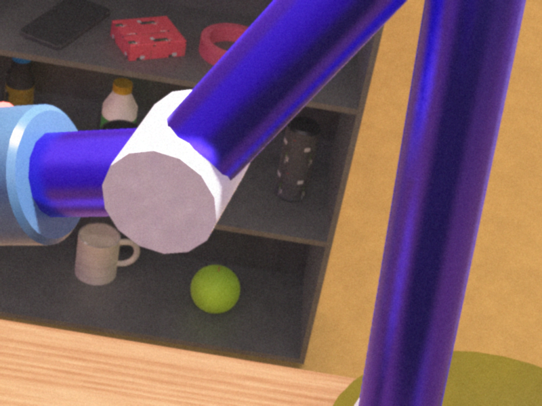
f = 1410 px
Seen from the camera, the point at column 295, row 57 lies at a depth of 59 cm.
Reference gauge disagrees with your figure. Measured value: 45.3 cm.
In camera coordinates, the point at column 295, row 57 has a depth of 45.3 cm.
